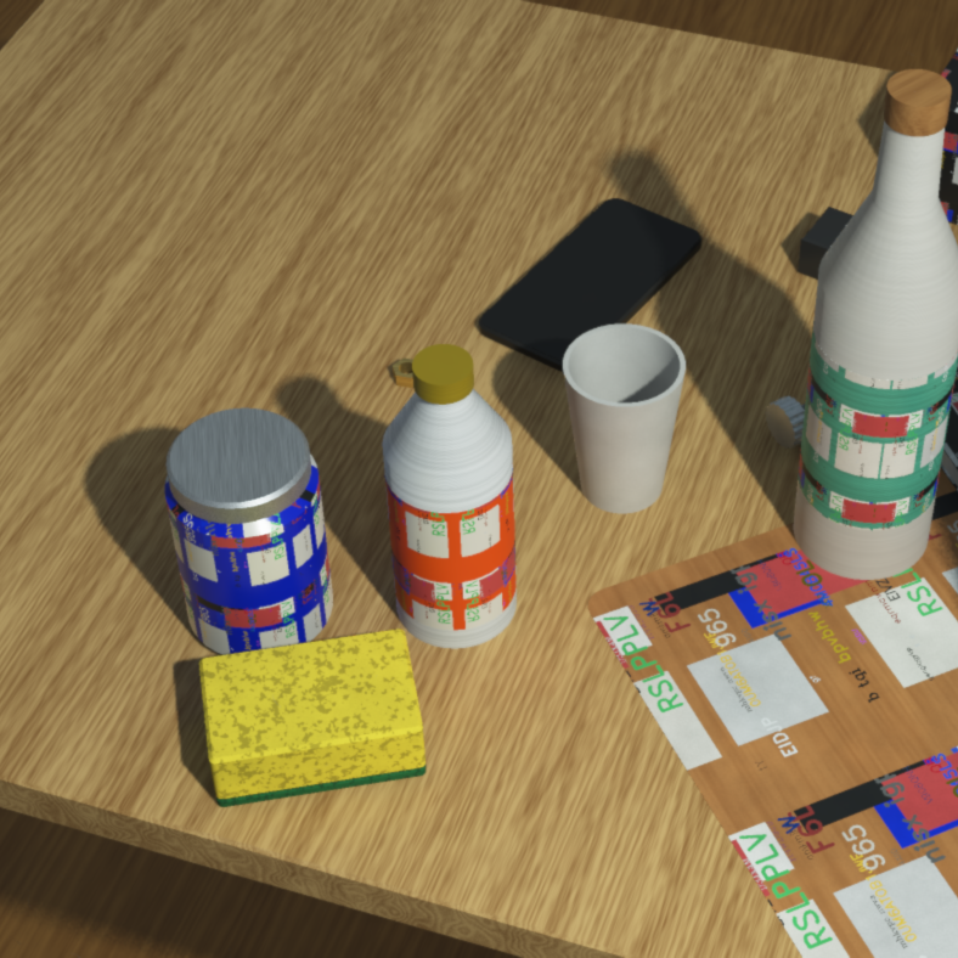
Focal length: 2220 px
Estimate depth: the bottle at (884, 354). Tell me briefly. Roughly 1107 mm.
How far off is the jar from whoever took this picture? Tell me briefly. It's roughly 1110 mm from the lens.
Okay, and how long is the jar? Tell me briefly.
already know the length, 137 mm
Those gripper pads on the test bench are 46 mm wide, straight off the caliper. No need to estimate: it's 137 mm.
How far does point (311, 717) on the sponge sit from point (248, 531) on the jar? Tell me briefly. Straight line: 106 mm.
